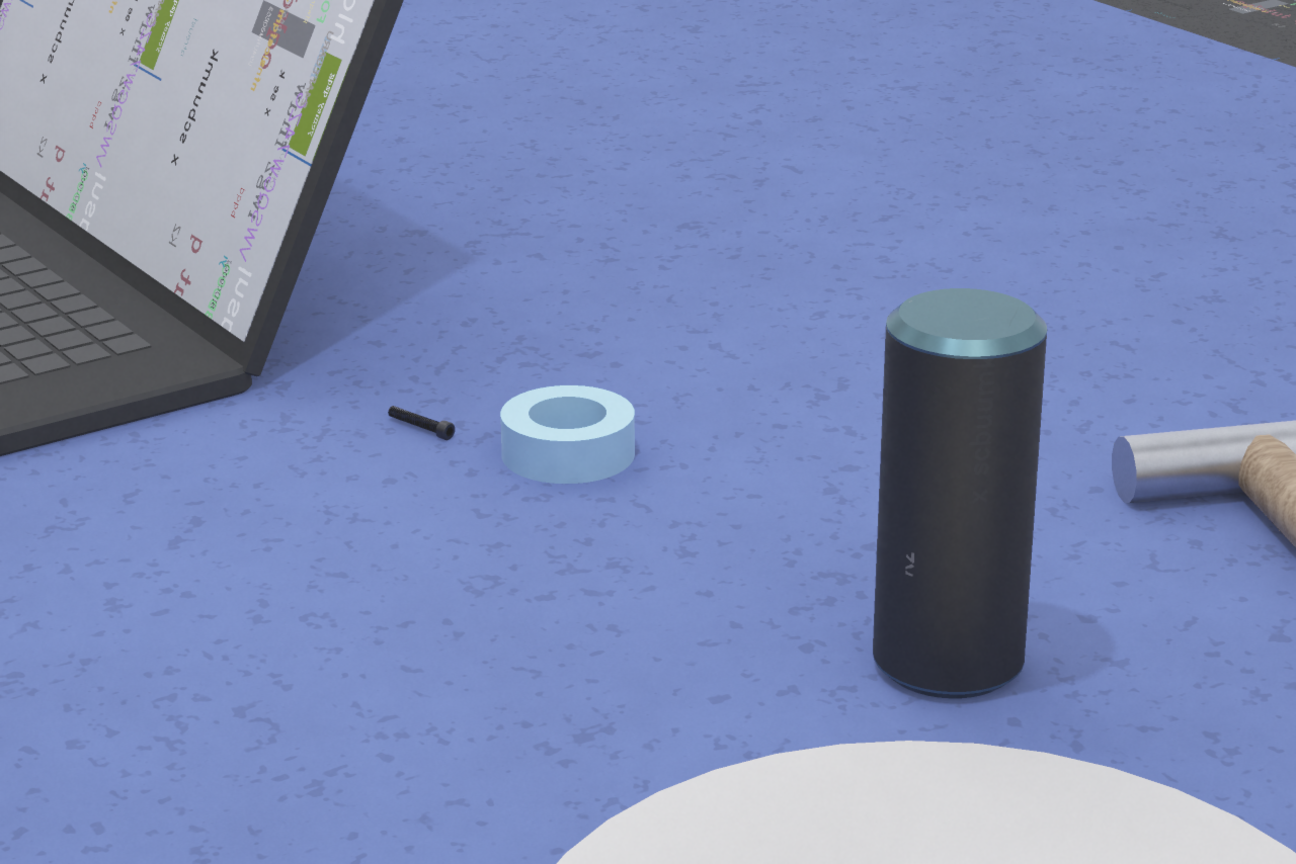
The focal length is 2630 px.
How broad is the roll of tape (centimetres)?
5.4 centimeters.
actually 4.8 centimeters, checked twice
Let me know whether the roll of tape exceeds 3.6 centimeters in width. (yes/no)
Yes.
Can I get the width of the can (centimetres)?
4.7 centimeters.
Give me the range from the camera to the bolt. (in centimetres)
98.4 centimeters.
